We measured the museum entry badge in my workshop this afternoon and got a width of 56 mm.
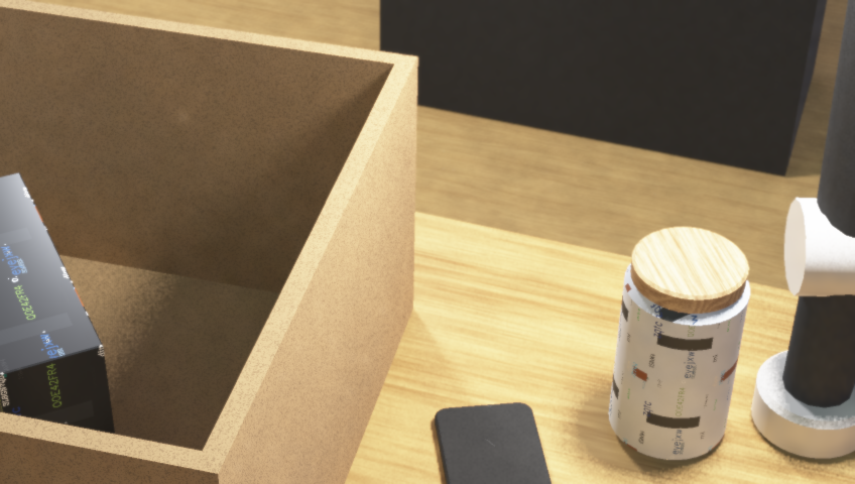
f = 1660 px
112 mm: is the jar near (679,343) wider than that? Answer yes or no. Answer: no
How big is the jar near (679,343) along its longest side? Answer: 157 mm
